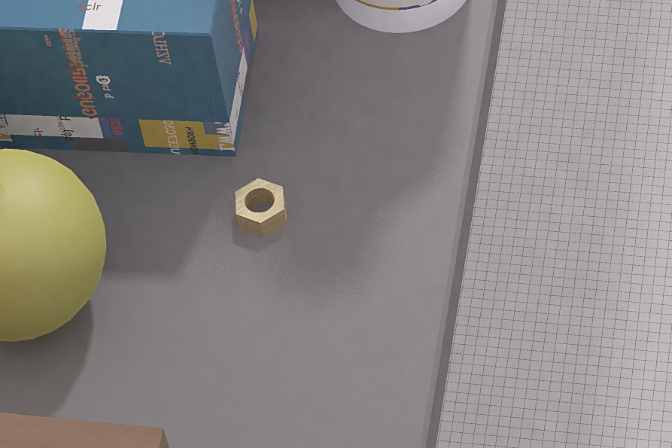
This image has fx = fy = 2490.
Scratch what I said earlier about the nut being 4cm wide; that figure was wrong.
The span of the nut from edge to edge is 2cm.
